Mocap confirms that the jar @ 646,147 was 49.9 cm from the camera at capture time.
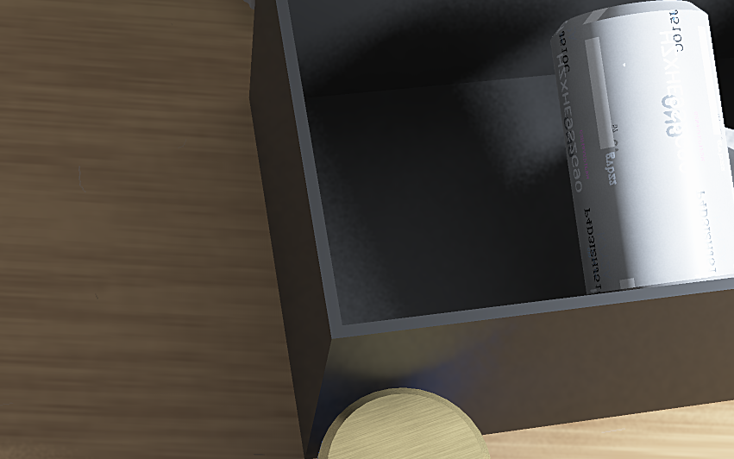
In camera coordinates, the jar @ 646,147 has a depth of 49.9 cm.
